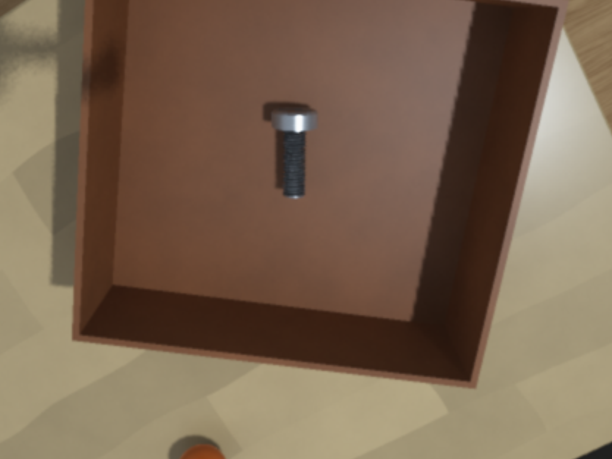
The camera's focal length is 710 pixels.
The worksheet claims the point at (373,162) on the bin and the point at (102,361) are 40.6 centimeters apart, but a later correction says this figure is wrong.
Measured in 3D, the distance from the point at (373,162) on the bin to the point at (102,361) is 25.6 centimeters.
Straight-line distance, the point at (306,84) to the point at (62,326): 25.6 centimeters.
